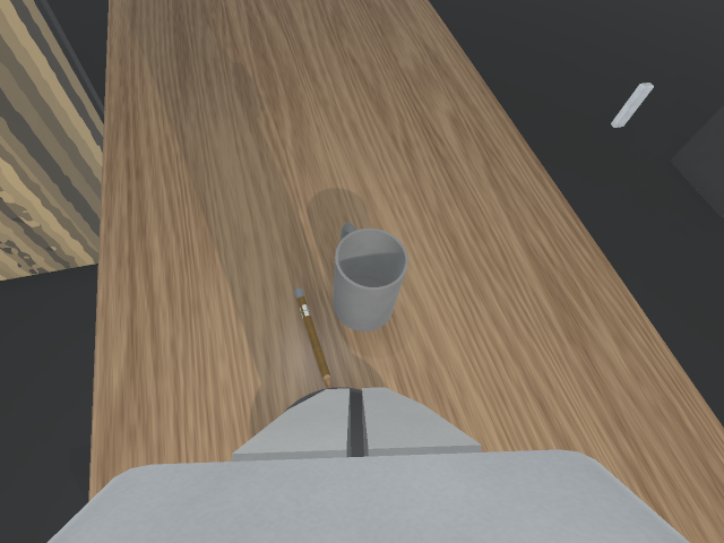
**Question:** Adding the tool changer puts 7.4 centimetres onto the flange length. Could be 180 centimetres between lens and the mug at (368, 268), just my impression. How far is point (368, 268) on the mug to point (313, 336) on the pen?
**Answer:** 10.7 centimetres

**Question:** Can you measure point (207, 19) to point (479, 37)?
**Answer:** 197.4 centimetres

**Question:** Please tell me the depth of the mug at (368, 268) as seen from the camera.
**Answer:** 50.5 centimetres

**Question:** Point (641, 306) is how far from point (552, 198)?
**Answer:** 112.5 centimetres

